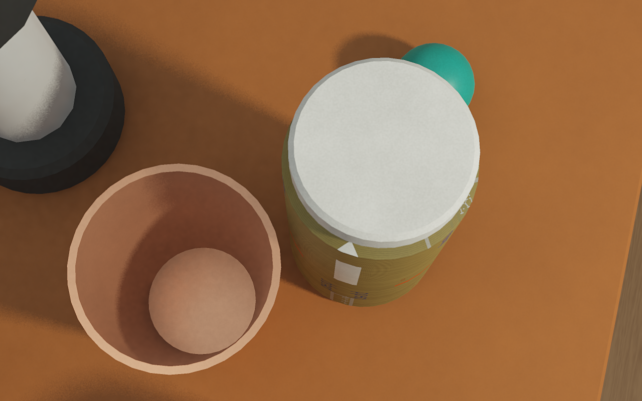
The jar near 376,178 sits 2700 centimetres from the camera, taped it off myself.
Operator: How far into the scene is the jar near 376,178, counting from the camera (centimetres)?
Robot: I think there's been a mix-up: it looks like 32.4 centimetres, not 2700 centimetres.
